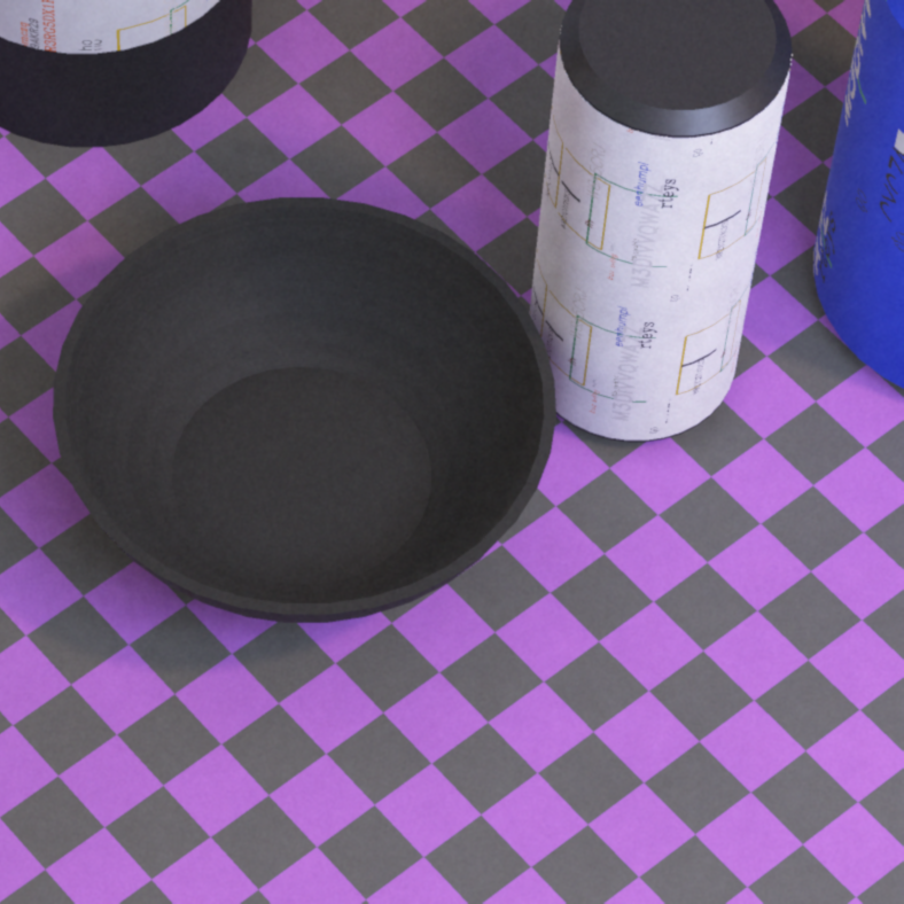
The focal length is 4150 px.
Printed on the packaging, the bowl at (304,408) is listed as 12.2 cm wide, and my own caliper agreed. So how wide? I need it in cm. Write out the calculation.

Real size ≈ 12.2 cm (as stated)
Answer: 12.2 cm
